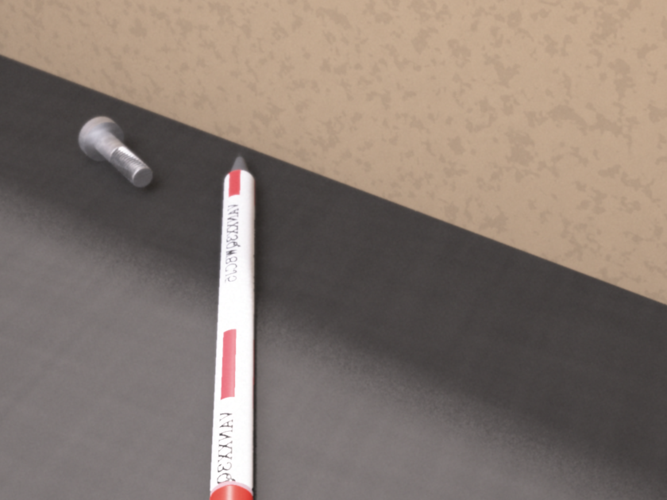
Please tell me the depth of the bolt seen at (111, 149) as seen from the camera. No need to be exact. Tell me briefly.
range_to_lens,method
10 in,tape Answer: 10 in from the camera.
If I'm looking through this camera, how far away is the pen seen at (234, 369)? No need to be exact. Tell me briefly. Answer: Depth: 8 in.
